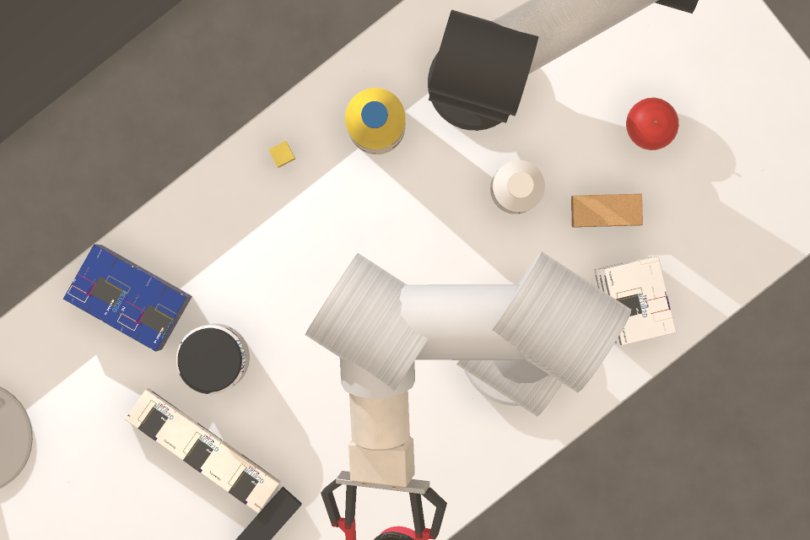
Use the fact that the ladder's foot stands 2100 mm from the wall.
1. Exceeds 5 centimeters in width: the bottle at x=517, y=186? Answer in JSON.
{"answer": true}
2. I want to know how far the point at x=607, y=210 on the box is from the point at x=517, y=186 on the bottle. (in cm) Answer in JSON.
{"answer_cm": 15}
